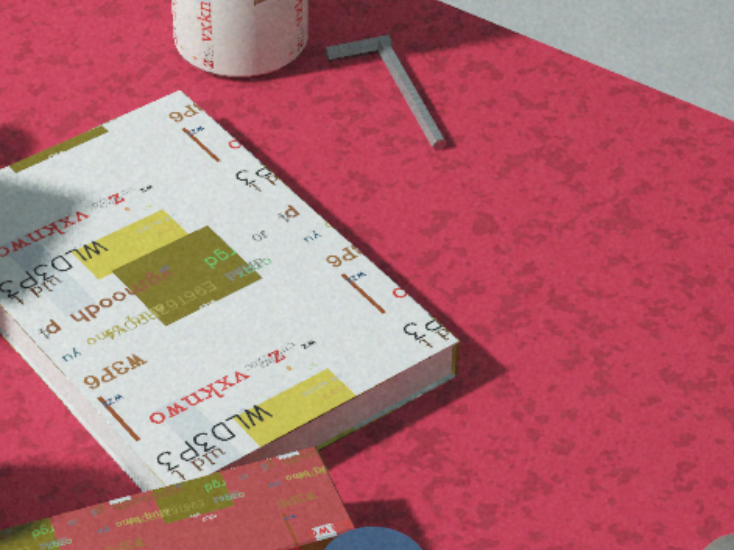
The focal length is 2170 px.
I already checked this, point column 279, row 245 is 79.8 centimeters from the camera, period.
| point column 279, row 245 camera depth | 79.8 centimeters. |
